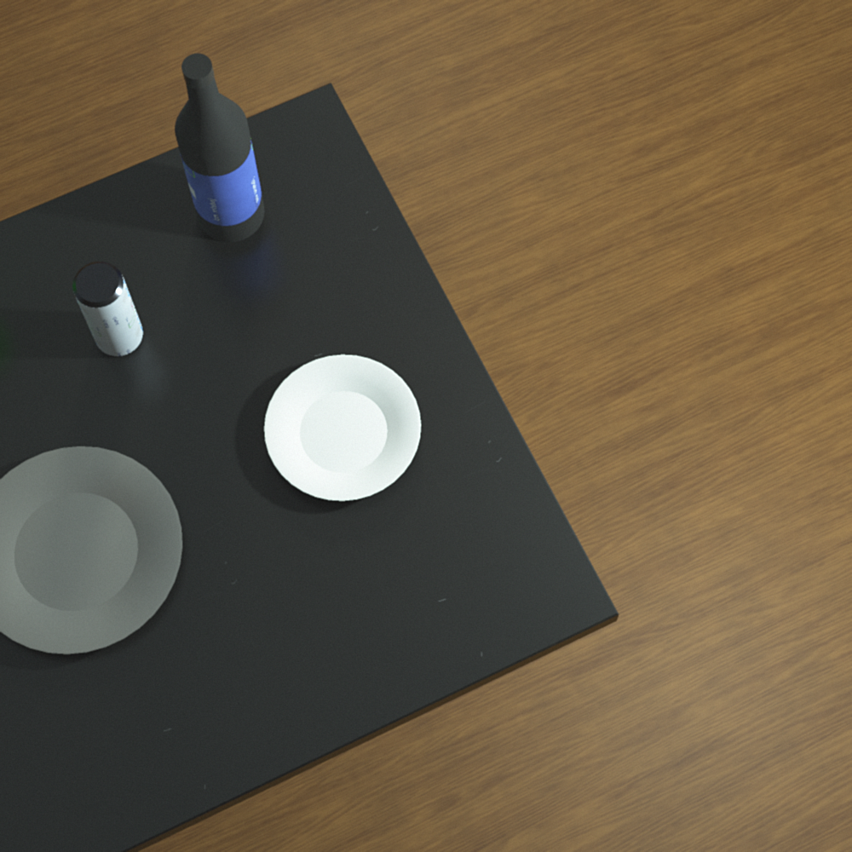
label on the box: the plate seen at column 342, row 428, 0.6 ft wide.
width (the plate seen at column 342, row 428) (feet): 0.6
